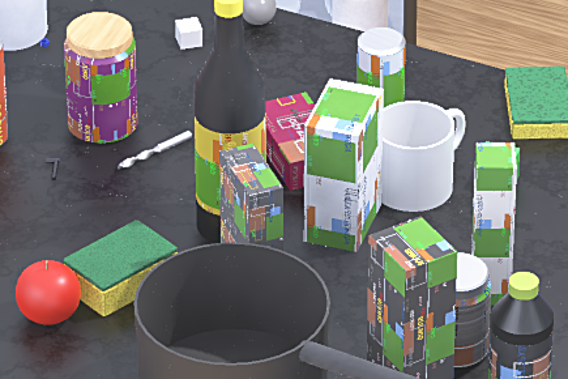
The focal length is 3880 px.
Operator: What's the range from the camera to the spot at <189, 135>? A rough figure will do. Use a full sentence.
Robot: Relative to the camera, the spot at <189, 135> sits at a depth of 4.4 m.
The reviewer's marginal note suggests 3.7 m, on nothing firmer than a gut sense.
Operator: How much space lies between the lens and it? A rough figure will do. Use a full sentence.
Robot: Relative to the camera, the spot at <189, 135> sits at a depth of 4.4 m.
